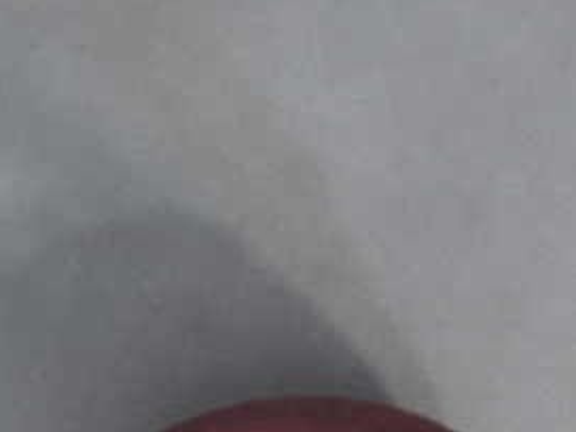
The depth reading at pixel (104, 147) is 156 mm.
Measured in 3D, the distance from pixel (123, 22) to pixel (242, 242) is 71 mm.
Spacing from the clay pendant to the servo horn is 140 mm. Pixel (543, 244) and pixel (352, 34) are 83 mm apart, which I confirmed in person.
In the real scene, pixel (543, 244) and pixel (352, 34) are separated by 83 mm, point to point.
